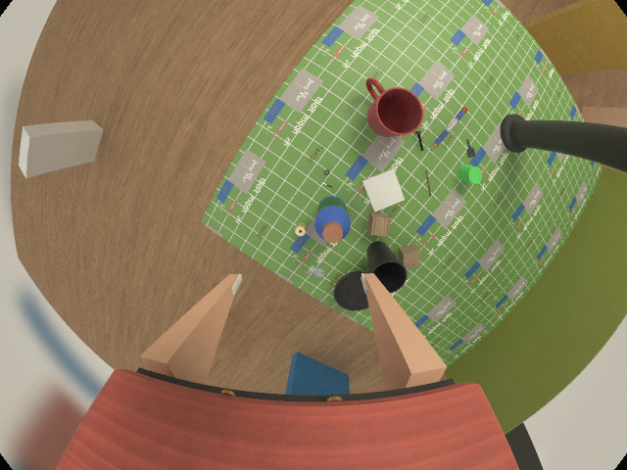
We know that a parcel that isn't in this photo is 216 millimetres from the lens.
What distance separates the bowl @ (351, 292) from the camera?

The camera is 542 millimetres from the bowl @ (351, 292).

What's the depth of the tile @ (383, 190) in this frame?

Depth: 449 millimetres.

